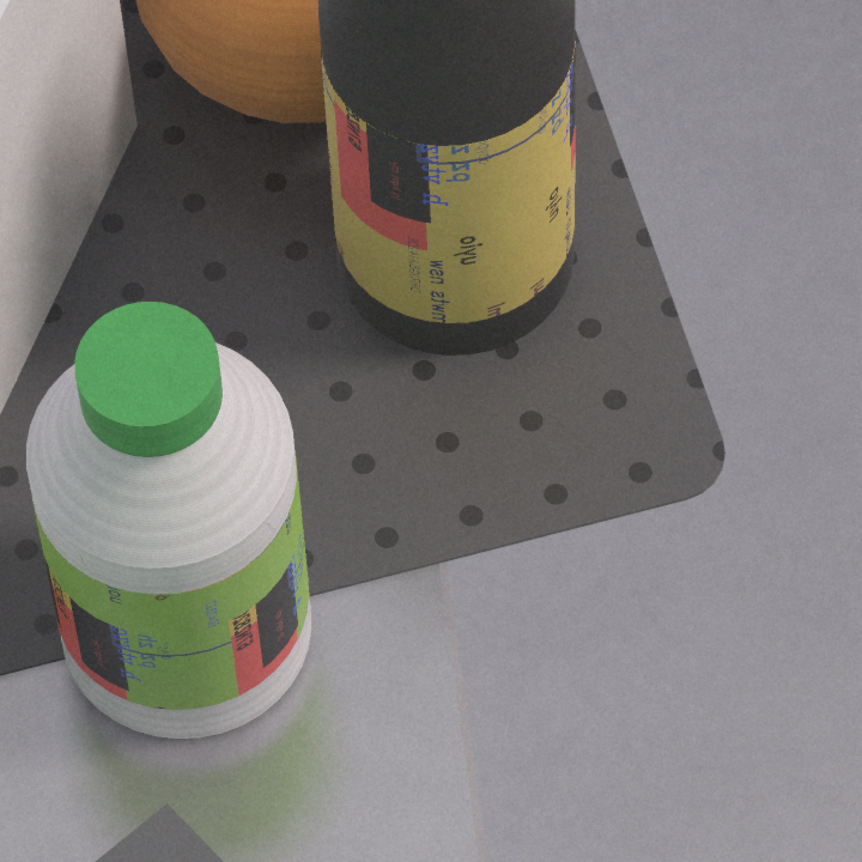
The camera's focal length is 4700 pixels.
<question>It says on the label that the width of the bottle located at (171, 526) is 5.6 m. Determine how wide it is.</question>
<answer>It looks closer to 5.6 centimeters, so I'd double-check that 5.6 m.</answer>
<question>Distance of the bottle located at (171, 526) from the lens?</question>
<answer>98.5 centimeters.</answer>
